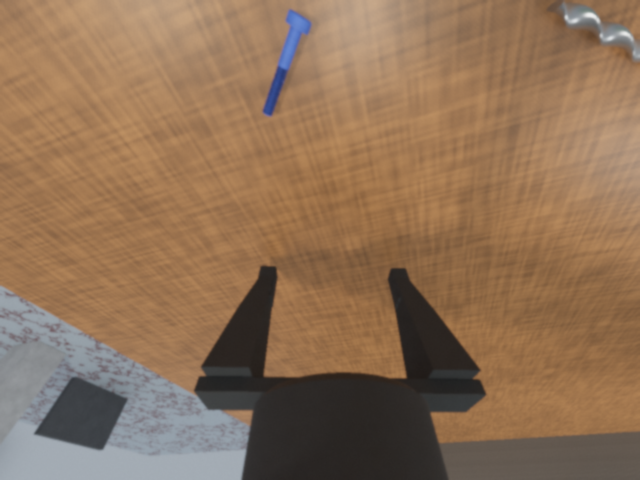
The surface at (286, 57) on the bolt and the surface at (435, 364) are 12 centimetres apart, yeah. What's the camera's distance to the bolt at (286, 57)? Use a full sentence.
The z-distance from the camera to the bolt at (286, 57) is 8.6 centimetres.

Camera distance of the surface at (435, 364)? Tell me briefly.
The depth at the surface at (435, 364) is 9.8 centimetres.

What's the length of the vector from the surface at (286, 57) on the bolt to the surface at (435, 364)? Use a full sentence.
The segment joining the surface at (286, 57) on the bolt and the surface at (435, 364) has a length of 12 centimetres.

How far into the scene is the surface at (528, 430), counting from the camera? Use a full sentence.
The camera is separated from the surface at (528, 430) by 41.5 centimetres.

